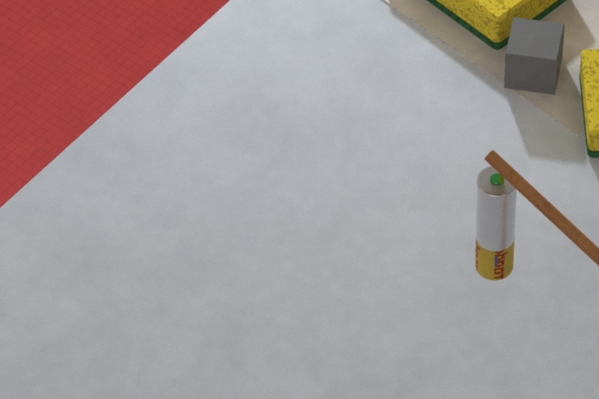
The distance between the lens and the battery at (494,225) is 86.8 cm.
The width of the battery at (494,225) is 1.8 cm.
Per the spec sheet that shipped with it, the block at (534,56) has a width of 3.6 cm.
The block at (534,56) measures 3.6 cm across.
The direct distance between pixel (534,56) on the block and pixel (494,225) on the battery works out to 36.3 cm.
